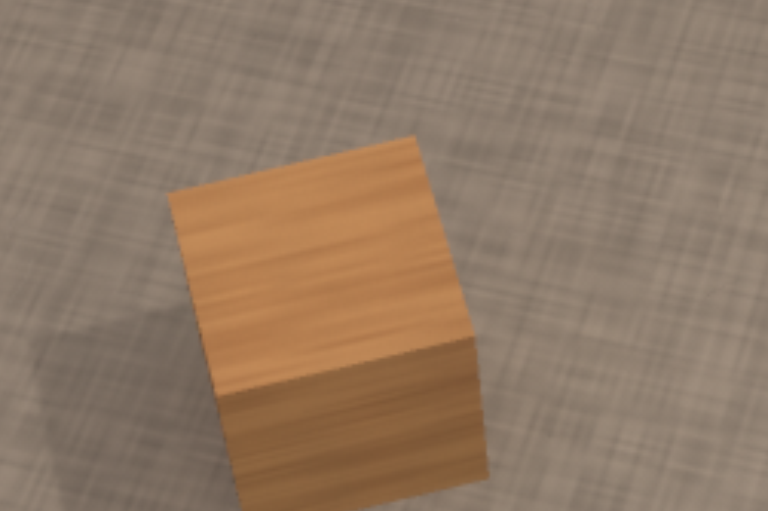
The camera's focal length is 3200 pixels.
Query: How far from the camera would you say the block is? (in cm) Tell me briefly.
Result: Around 71.2 centimetres.
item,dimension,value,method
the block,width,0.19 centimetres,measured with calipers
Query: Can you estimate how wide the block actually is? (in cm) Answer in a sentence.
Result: 0.19 centimetres can't be right. It looks like about 5.9 centimetres.
